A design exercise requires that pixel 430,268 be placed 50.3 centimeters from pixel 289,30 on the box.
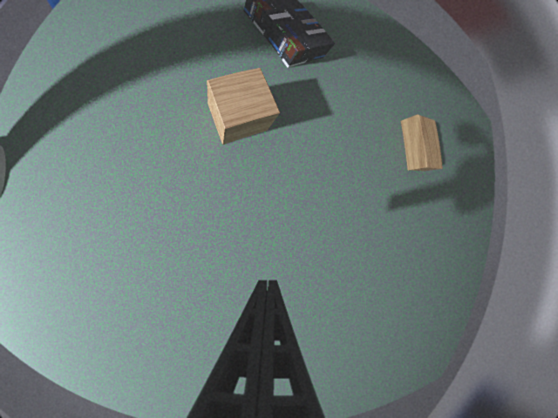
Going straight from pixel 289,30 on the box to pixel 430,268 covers 40.2 centimeters.
